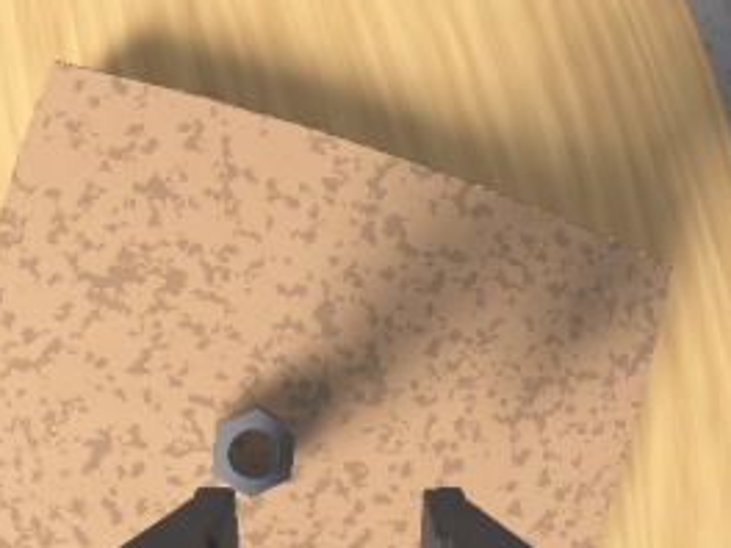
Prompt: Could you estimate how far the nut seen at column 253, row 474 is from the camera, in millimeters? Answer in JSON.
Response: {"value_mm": 138}

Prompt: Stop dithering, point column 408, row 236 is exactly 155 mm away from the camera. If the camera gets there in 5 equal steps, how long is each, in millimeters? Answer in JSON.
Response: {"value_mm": 31}

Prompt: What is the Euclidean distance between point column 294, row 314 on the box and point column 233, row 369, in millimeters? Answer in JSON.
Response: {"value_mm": 21}

